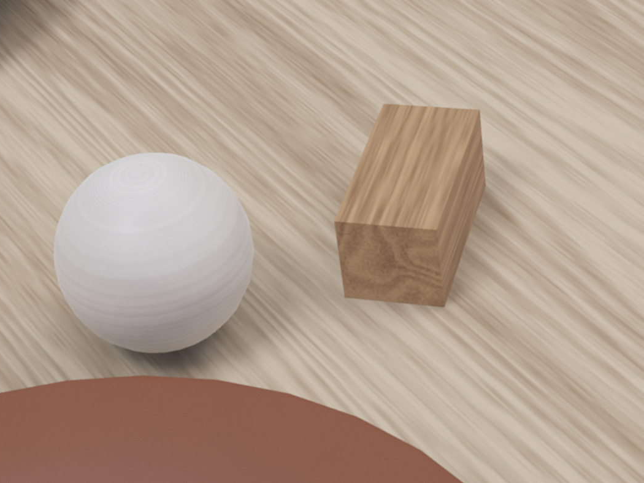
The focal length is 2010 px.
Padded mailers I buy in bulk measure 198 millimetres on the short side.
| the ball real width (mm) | 55 |
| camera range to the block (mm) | 559 |
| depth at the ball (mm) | 532 |
